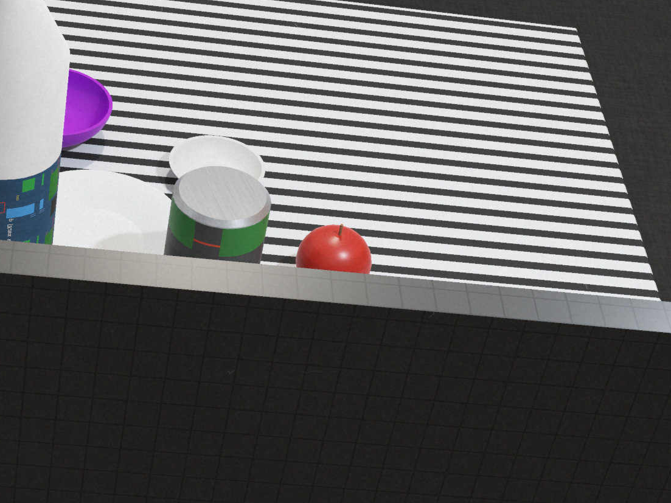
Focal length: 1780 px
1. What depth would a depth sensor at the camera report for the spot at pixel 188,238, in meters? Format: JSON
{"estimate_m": 1.32}
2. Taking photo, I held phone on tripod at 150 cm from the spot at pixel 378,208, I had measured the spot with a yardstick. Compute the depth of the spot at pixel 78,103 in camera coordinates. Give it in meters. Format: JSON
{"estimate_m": 1.53}
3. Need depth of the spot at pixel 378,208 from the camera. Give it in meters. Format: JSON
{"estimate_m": 1.5}
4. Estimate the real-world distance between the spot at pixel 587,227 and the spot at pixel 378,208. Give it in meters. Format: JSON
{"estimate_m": 0.18}
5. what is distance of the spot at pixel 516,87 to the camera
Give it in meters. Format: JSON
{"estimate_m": 1.69}
